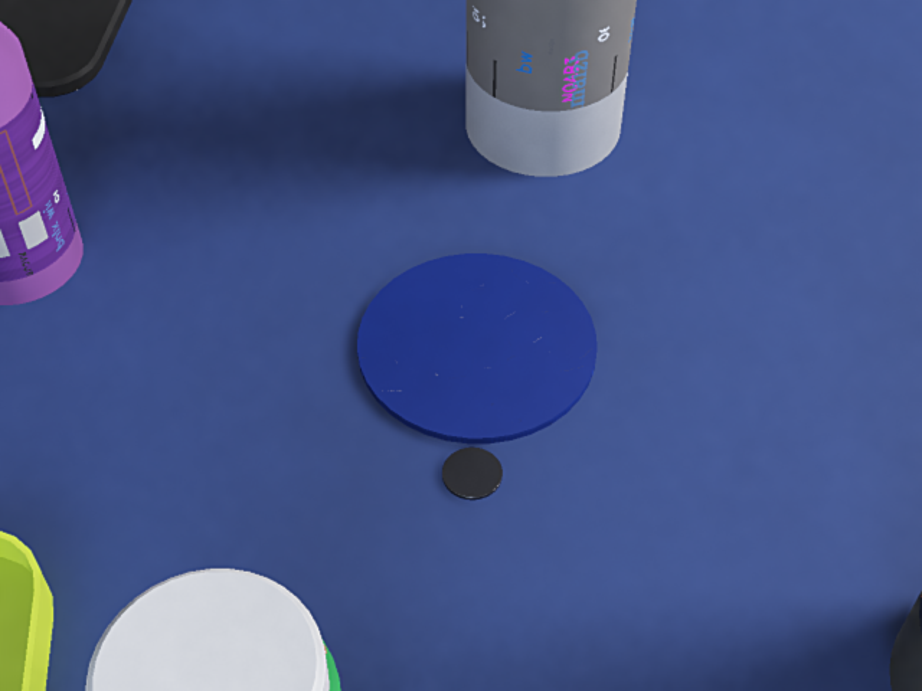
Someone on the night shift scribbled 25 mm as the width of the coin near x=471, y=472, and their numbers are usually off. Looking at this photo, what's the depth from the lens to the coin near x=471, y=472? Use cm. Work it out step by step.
Real size ≈ 2.3 cm
Edges: (442, 473), (502, 473)
Apparent size = 502 - 442 = 60 px
Focal length ≈ 1340 px
Distance = focal length * real size / apparent size = 1340 * 2.3 / 60 = 51.4 cm
